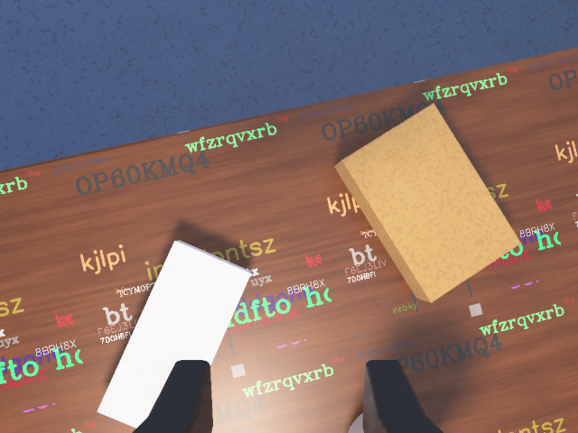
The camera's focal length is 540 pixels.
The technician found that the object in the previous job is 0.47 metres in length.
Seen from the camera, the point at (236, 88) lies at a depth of 1.179 metres.
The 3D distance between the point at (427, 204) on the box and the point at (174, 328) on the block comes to 0.166 metres.
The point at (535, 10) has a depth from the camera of 1.238 metres.
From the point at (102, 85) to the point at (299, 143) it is 0.934 metres.
